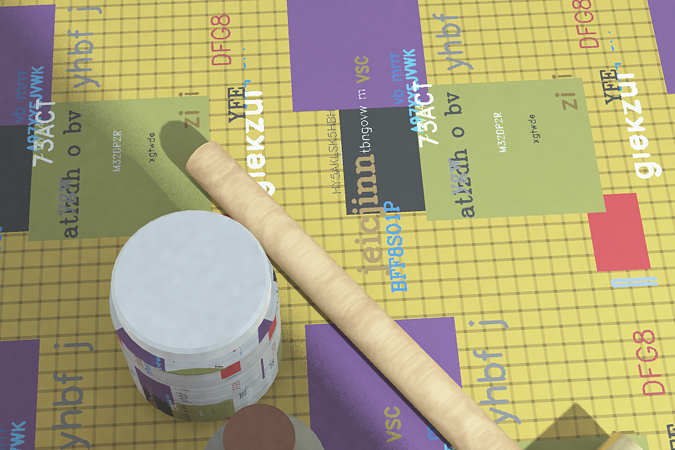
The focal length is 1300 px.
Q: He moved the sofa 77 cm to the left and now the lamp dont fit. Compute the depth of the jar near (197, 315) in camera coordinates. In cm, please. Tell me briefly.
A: Roughly 62.3cm.
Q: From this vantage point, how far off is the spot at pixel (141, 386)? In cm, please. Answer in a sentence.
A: It's roughly 68.1cm from the lens.
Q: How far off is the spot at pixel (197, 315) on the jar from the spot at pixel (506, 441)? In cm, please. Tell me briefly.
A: About 17.5cm, straight-line.
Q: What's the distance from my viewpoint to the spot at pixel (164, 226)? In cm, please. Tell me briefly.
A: Roughly 64.5cm from the viewpoint.
